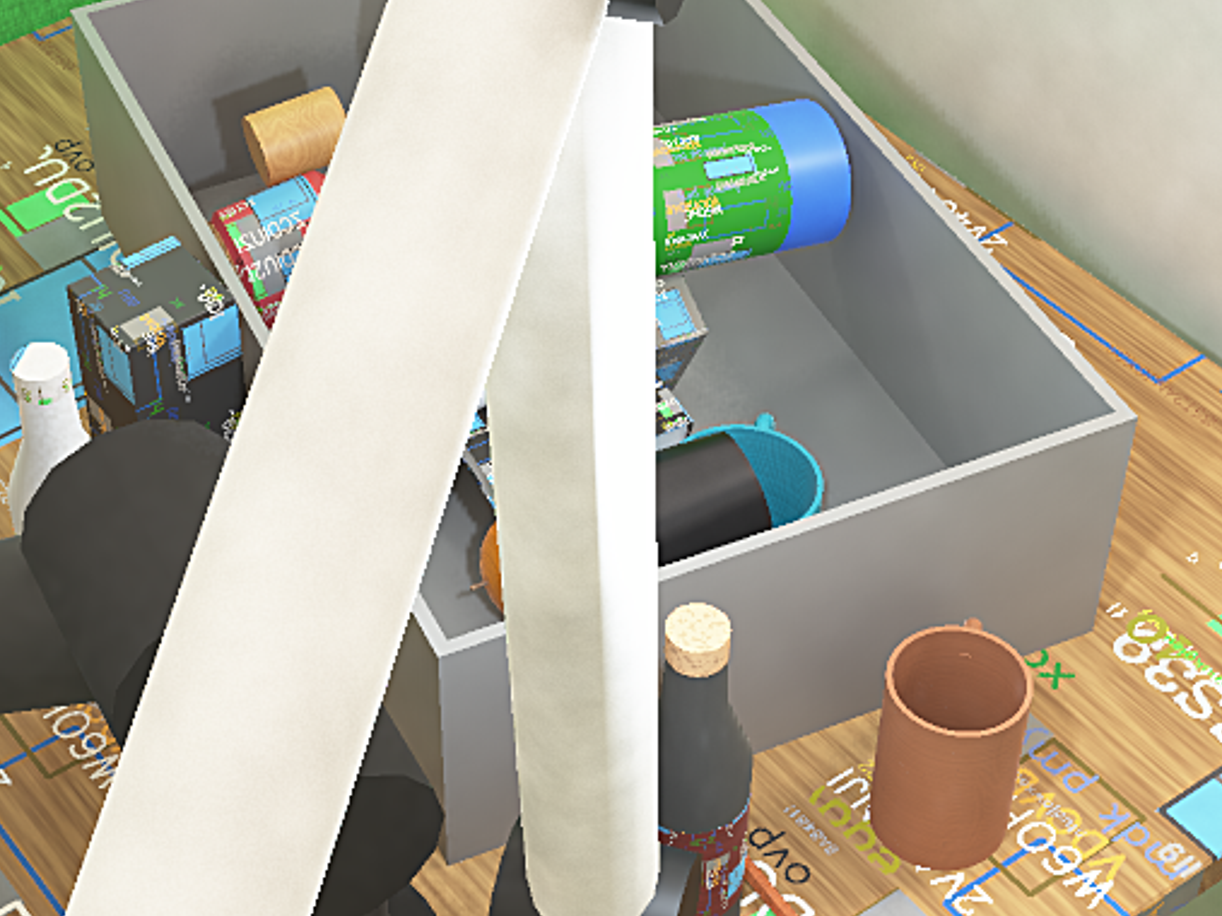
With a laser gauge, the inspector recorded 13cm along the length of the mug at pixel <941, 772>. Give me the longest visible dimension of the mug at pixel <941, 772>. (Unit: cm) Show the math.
Physical size = 13.0 cm (given)
There's nothing to calculate: the length is 13.0 cm.
